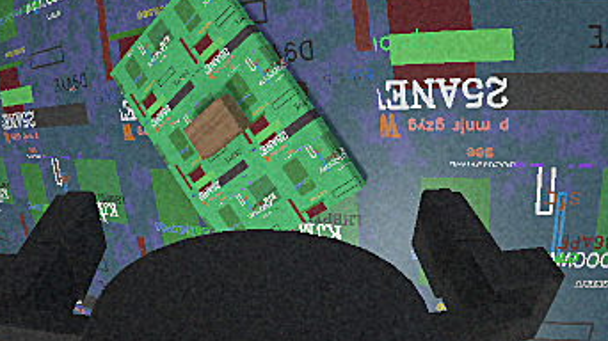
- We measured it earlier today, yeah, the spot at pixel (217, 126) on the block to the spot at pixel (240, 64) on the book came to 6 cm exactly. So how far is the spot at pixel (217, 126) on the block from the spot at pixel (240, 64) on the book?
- 6 cm.
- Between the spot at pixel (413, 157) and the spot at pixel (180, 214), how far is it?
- 27 cm.
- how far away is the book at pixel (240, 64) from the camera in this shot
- 39.1 cm.
